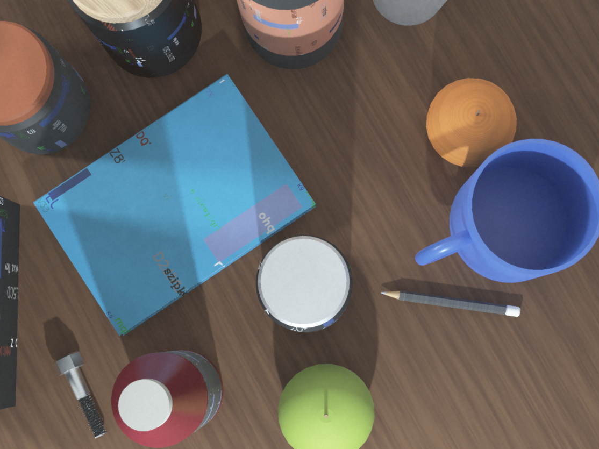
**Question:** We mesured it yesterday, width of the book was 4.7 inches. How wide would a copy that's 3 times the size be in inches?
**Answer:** 14.1 inches.

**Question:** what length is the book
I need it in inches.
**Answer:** 6.8 inches.

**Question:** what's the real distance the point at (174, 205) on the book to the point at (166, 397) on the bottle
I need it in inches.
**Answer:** 8 inches.

